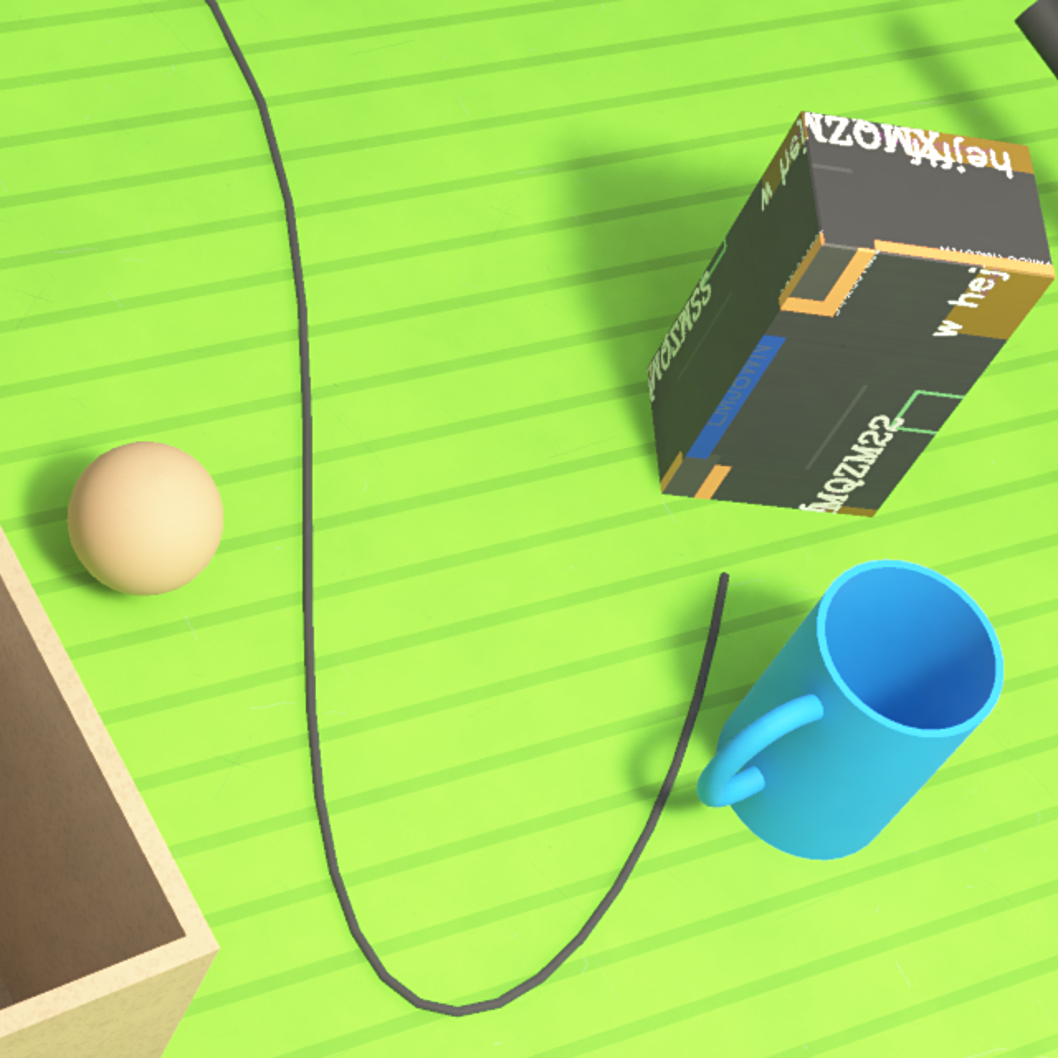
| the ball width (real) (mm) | 55 |
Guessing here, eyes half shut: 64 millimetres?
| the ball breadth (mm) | 55 |
